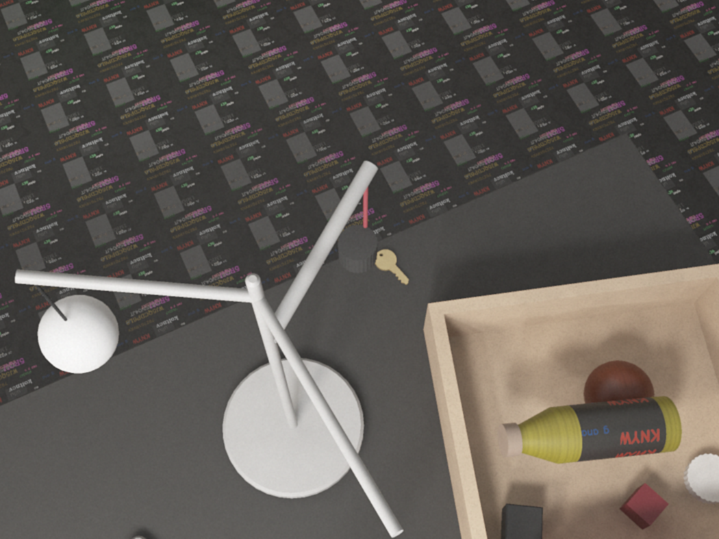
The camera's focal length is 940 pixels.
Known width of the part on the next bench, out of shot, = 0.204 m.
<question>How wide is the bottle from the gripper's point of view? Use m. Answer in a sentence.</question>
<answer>The physical width of the bottle comes out to 0.049 m.</answer>
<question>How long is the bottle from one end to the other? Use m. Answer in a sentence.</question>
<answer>The overall length of the bottle works out to 0.166 m.</answer>
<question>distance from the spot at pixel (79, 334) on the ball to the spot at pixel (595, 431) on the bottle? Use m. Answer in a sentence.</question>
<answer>Measured in 3D, the distance from the spot at pixel (79, 334) on the ball to the spot at pixel (595, 431) on the bottle is 0.454 m.</answer>
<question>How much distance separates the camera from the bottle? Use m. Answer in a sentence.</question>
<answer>Measured from the camera, the bottle is 0.832 m away.</answer>
